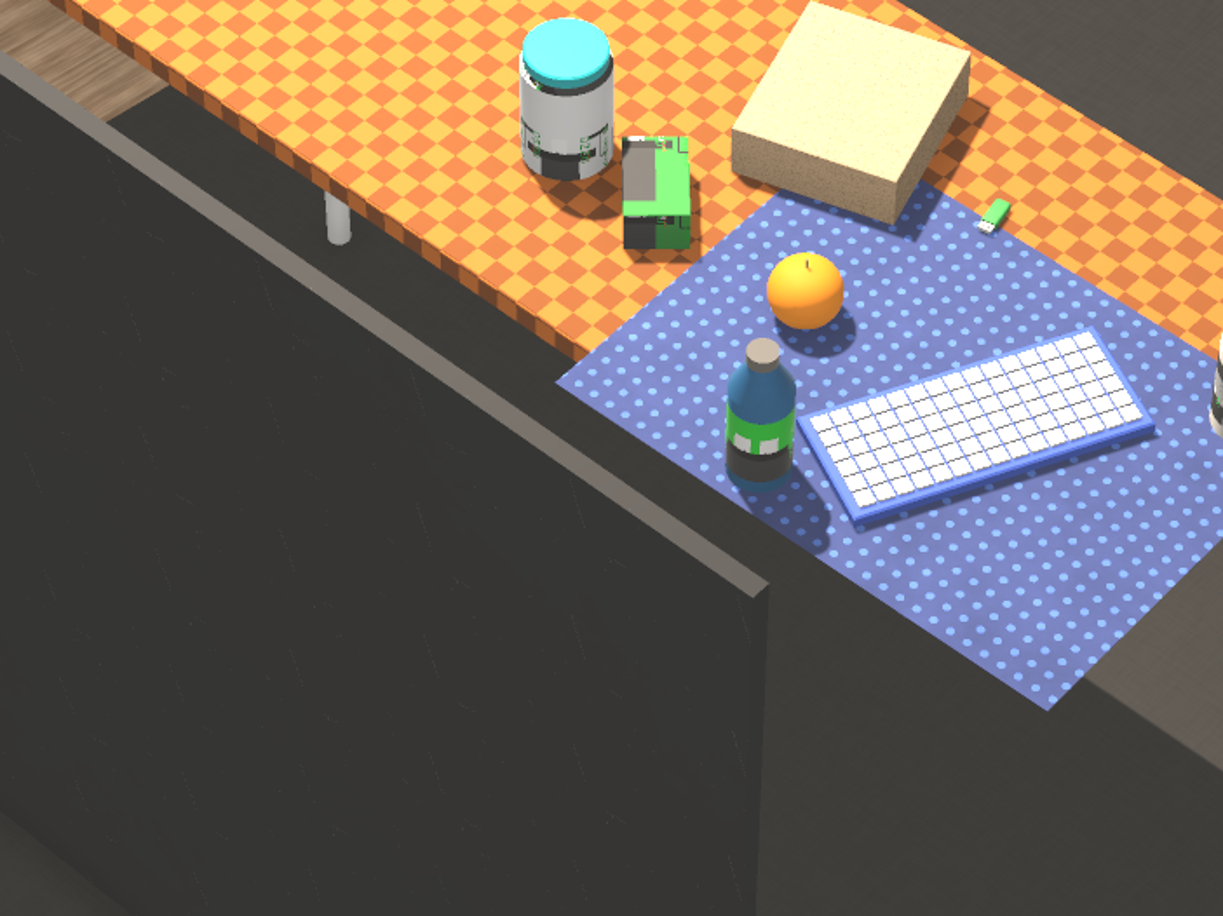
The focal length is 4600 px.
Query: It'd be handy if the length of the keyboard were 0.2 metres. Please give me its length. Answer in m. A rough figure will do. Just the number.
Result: 0.3
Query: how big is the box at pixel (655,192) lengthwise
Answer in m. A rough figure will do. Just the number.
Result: 0.1
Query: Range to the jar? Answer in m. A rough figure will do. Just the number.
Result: 4.3
